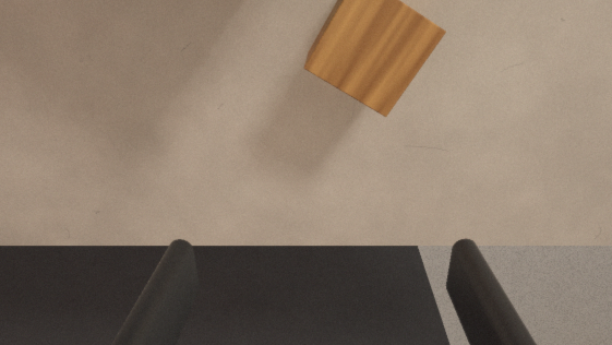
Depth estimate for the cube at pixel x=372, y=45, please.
124 millimeters
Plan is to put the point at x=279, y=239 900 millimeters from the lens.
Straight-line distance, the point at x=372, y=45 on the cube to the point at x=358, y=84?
13 millimeters
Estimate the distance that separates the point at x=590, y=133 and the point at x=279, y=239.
151 millimeters
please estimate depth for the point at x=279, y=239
202 millimeters
